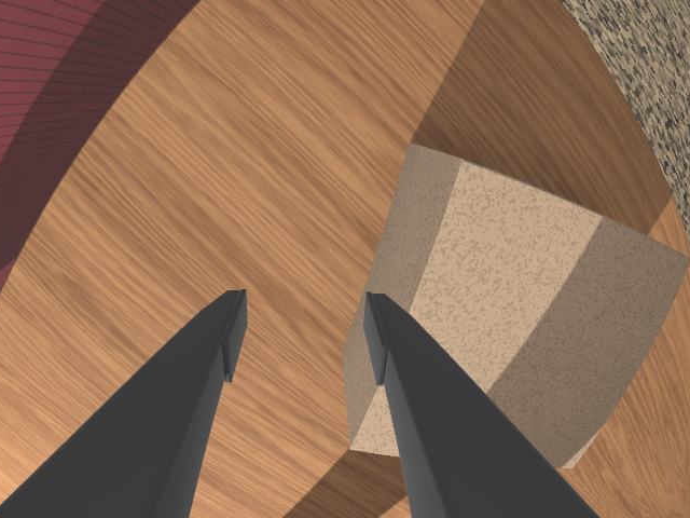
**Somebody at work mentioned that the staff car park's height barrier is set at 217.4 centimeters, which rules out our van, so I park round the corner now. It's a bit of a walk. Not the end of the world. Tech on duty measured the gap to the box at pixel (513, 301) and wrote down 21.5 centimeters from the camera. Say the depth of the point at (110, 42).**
65.6 centimeters

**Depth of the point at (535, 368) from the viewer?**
23.2 centimeters

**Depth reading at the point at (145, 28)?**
73.1 centimeters

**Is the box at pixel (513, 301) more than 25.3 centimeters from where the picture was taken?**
nope

